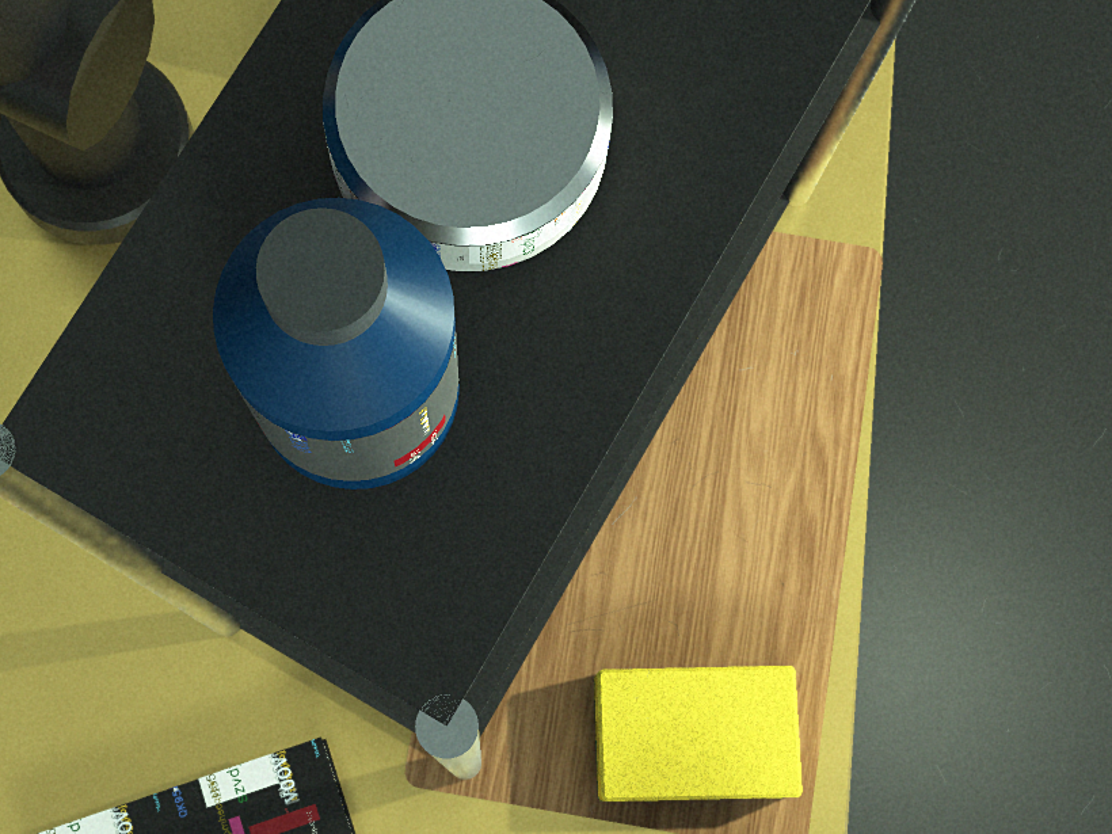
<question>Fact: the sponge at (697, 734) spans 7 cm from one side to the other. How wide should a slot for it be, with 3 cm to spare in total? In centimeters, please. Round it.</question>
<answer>10 cm</answer>
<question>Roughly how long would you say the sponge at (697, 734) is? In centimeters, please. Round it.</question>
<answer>11 cm</answer>
